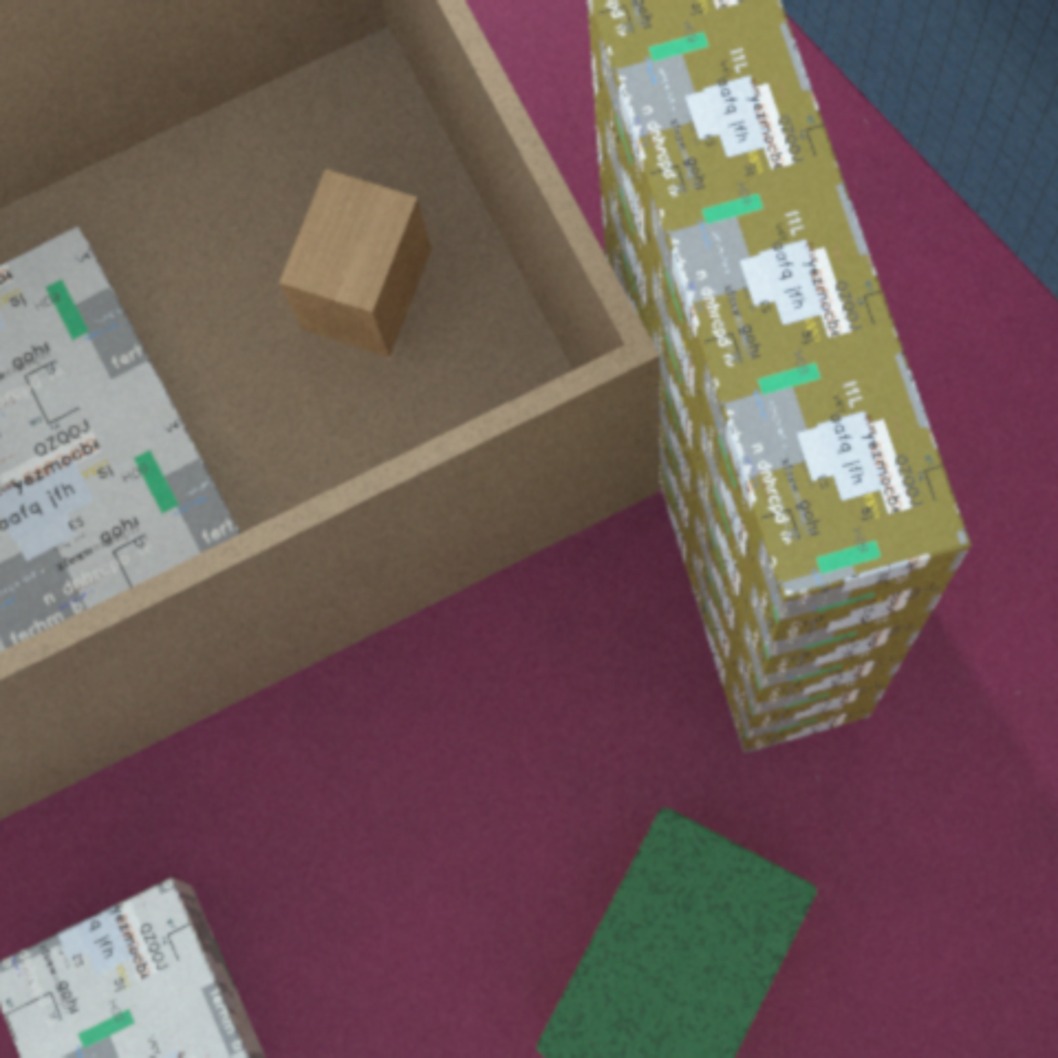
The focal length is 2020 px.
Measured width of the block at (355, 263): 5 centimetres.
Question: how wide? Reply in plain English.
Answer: 5 centimetres, as you mentioned.

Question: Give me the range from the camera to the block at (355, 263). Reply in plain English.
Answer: The depth is 75 centimetres.

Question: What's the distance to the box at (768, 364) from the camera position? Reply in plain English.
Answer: The camera is 52 centimetres from the box at (768, 364).

